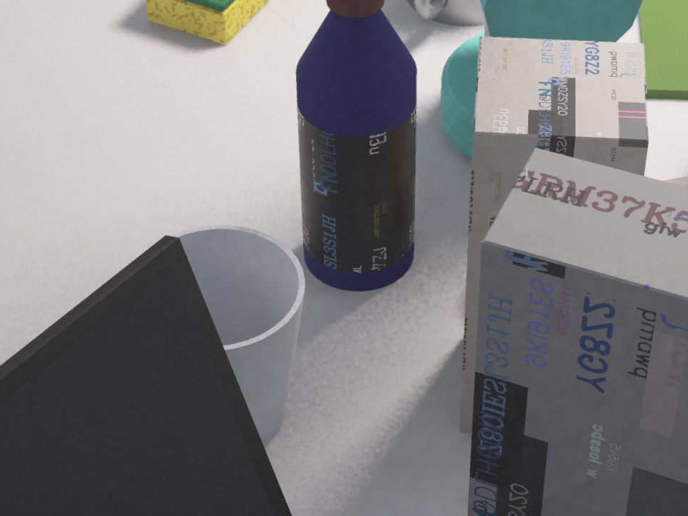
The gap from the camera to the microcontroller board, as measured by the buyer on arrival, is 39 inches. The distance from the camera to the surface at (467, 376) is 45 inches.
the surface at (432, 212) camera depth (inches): 53
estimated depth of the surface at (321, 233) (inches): 49
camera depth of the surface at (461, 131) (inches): 54
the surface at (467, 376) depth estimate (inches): 45
